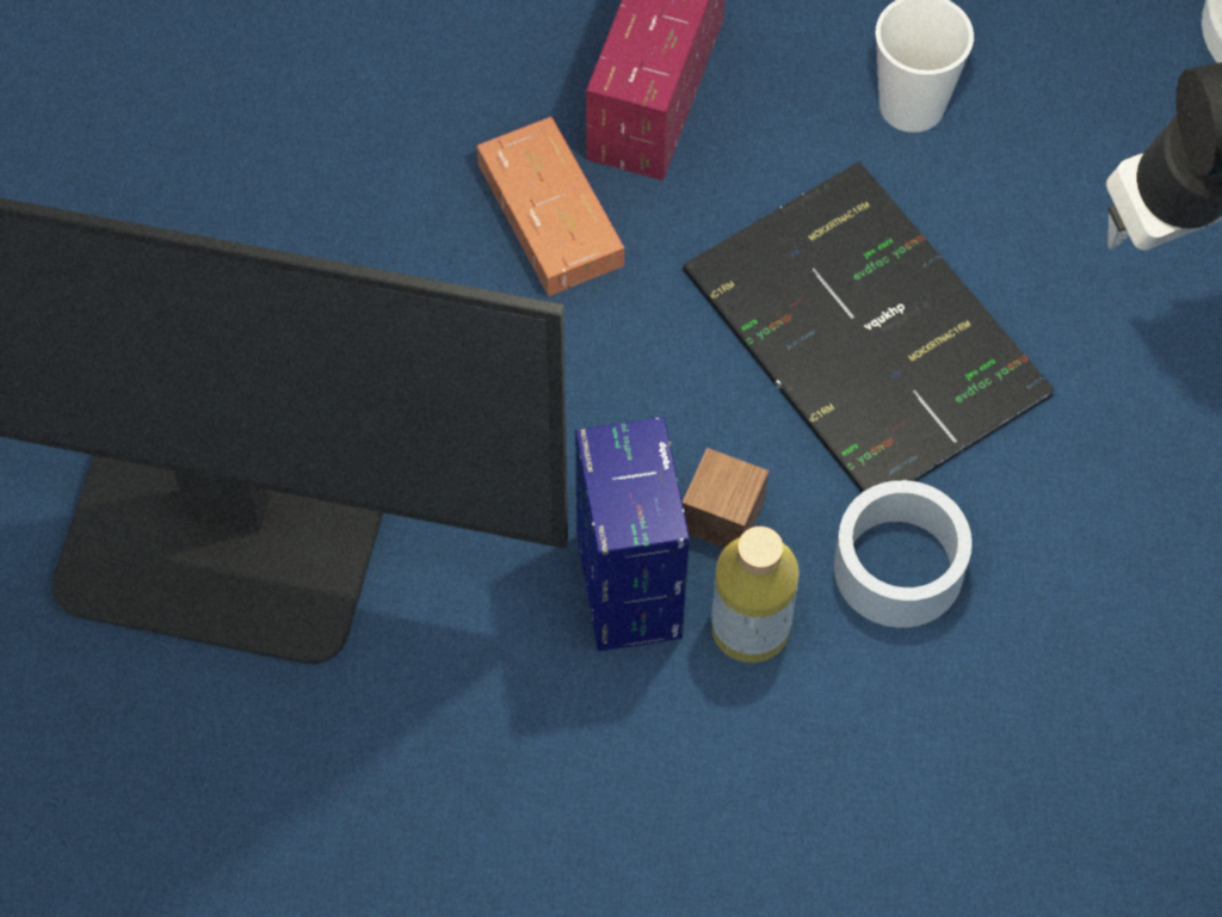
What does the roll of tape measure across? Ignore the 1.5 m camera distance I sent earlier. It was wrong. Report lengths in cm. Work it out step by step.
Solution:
Depth: about 198.5 cm
Edges: (838, 541), (966, 566)
Apparent span = sqrt((966 - 838)^2 + (566 - 541)^2) = 130 px
Focal length: about 2780 px
Physical span = depth * apparent span / focal length = 198.5 * 130 / 2780 = 9.3 cm
